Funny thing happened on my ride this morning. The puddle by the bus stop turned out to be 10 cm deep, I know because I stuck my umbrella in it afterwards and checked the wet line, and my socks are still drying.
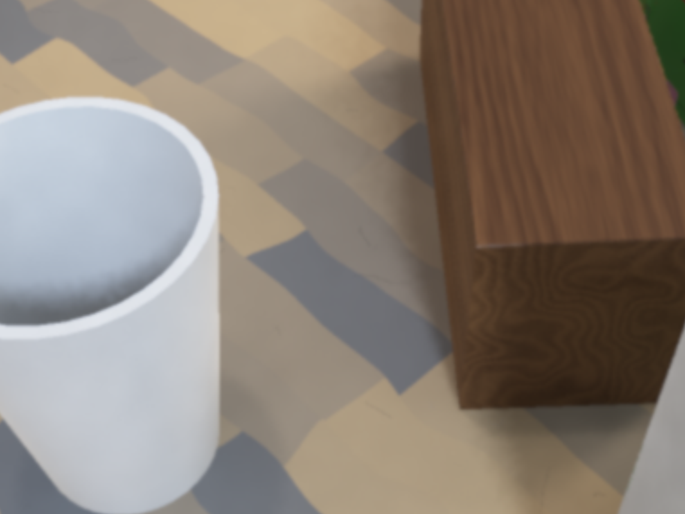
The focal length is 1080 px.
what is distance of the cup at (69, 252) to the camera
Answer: 27.2 cm.
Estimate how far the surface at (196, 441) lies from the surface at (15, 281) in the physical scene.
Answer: 6 cm.
